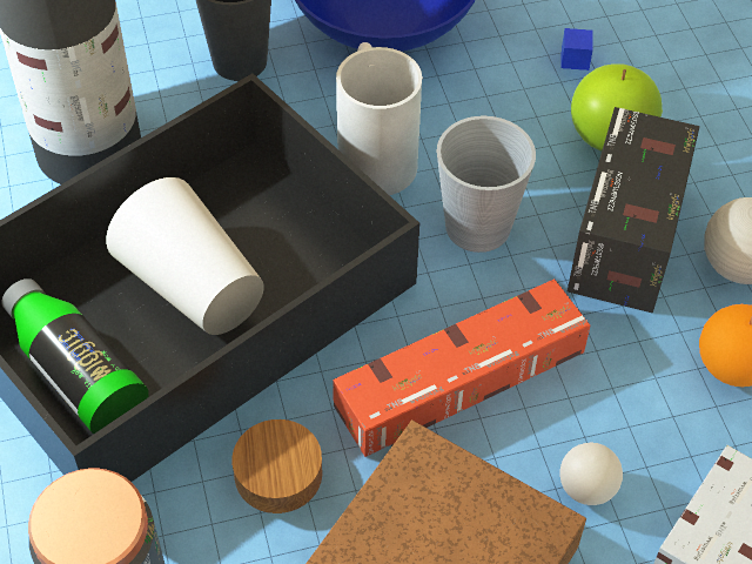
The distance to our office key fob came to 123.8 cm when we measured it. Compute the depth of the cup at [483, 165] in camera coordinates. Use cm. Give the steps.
Actual span ~ 6.4 cm
Endpoints: (441, 184), (526, 184)
Span in pixels = 526 - 441 = 85 px
Focal length ~ 1390 px
Depth = focal length * actual span / span in pixels = 1390 * 6.4 / 85 = 104.7 cm
